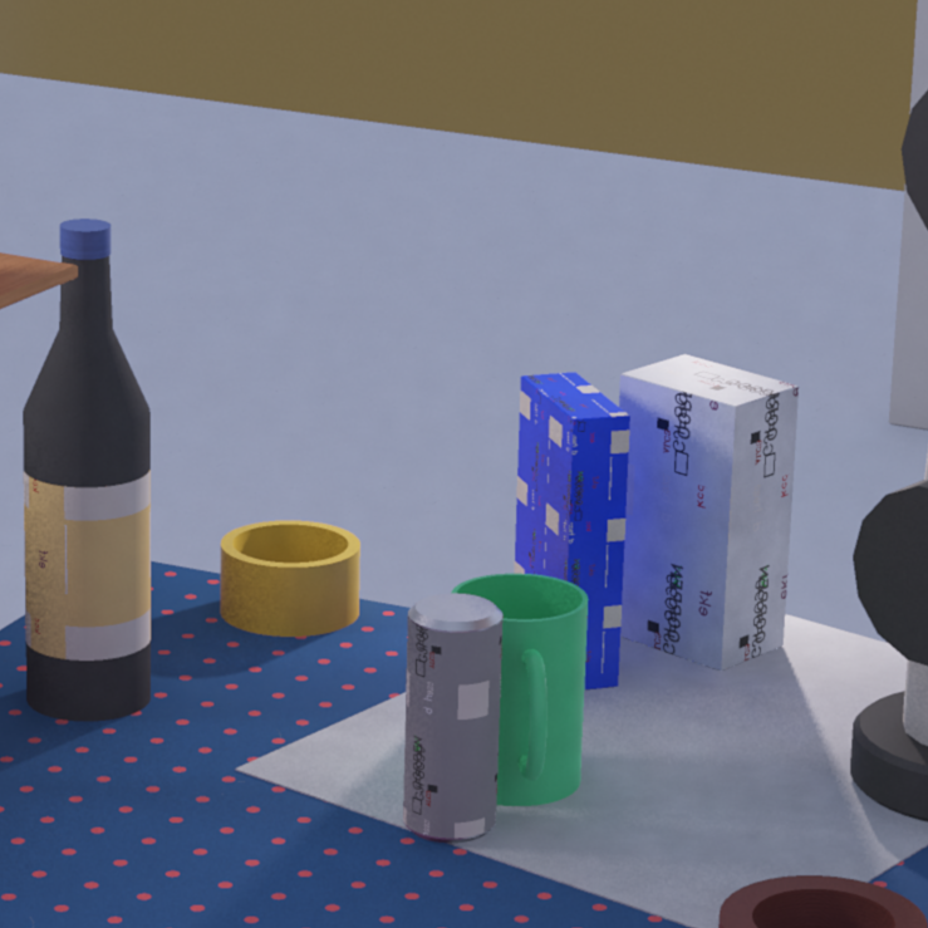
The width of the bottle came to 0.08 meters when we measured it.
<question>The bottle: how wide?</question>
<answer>0.08 meters wide.</answer>
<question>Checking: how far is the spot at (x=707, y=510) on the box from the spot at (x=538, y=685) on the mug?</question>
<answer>It comes to 0.31 meters.</answer>
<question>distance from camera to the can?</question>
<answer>2.13 meters from the camera.</answer>
